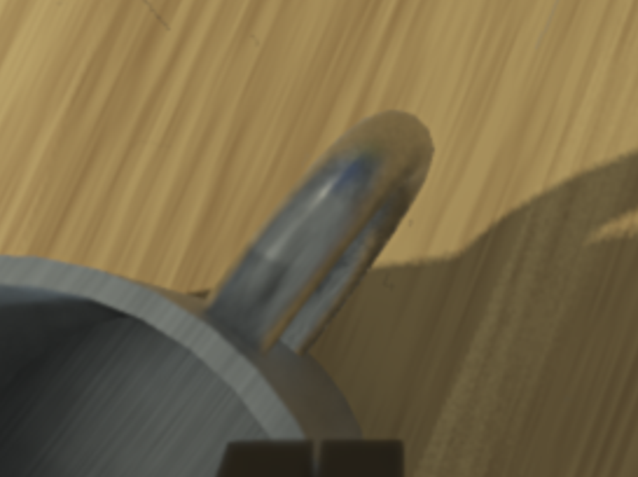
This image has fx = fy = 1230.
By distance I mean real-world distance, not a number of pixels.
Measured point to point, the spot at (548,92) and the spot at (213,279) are 0.07 m apart.
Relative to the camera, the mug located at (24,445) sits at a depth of 0.222 m.
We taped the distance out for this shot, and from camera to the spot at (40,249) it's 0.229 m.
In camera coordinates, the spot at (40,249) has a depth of 0.229 m.
